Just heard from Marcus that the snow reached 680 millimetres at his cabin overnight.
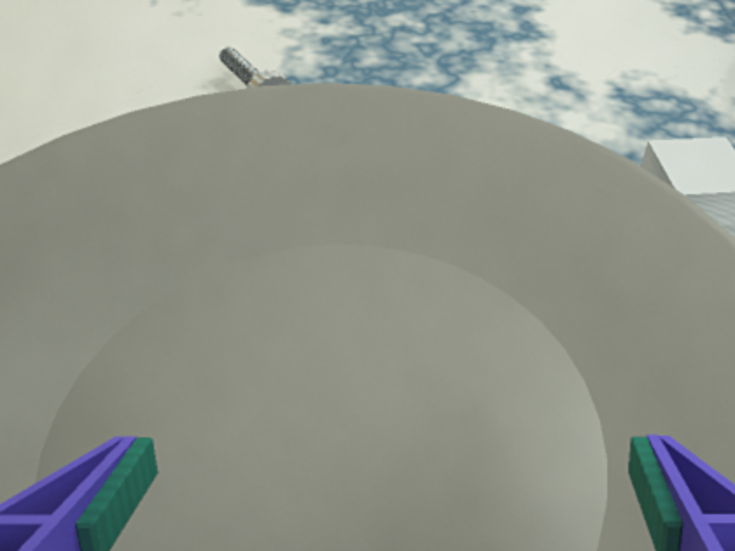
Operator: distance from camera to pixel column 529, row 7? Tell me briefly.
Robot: Around 296 millimetres.
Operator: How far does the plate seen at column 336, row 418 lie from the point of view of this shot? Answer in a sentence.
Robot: The depth is 162 millimetres.
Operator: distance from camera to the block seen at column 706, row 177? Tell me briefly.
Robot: 187 millimetres.
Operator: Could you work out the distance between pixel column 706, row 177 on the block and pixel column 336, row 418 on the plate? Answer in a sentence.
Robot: I'd say 111 millimetres.
